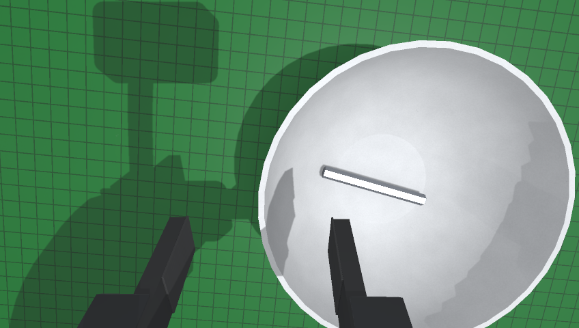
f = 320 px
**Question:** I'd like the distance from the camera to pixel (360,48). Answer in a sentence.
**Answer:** The depth is 210 mm.

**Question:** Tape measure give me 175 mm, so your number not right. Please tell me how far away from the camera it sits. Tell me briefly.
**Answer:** 175 mm.

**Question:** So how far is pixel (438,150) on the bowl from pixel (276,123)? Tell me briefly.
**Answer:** 93 mm

